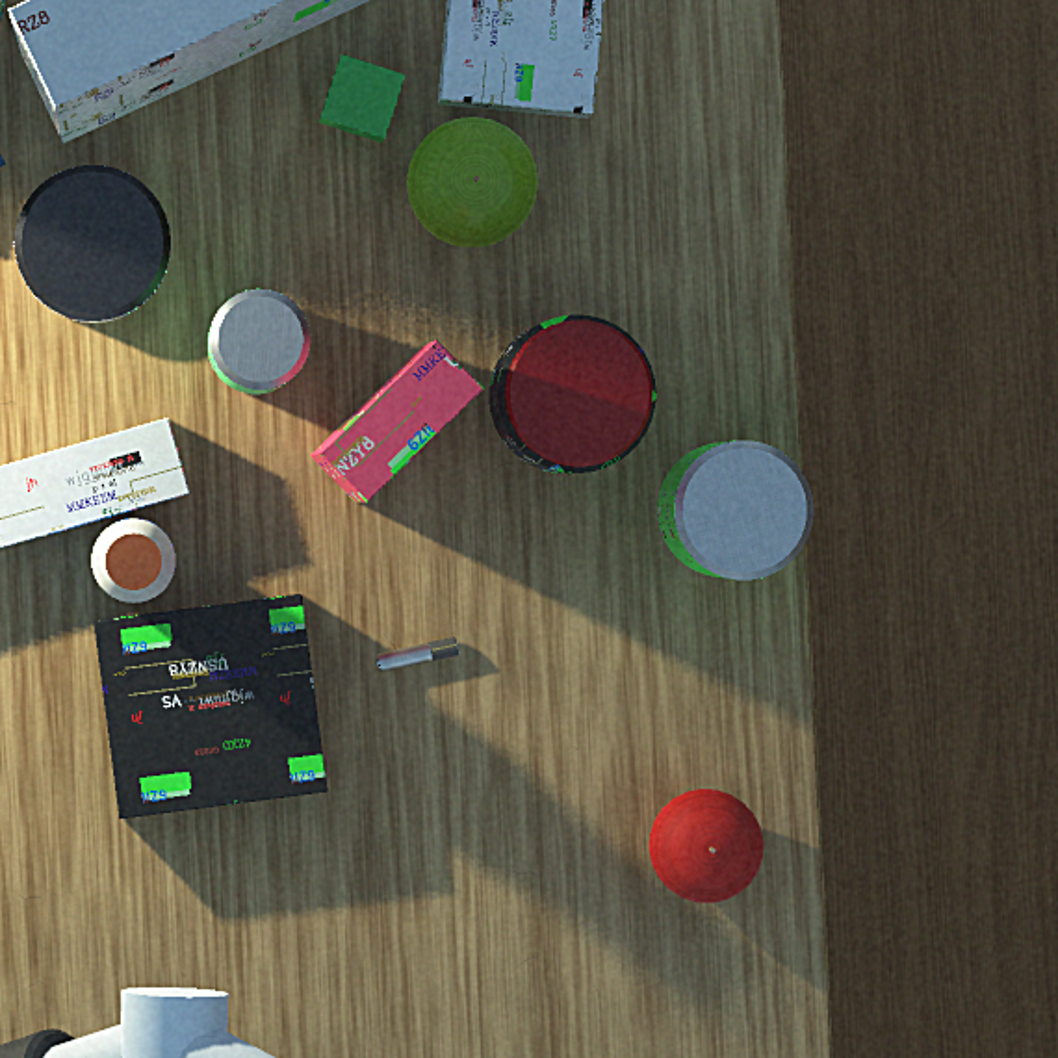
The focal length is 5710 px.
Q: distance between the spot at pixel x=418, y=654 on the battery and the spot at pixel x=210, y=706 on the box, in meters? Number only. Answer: 0.12
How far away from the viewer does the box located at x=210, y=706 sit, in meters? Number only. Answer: 3.1
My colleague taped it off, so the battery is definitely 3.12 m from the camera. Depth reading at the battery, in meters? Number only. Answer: 3.12
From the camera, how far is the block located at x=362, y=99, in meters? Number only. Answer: 3.1
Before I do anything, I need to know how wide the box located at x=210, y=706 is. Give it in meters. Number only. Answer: 0.11
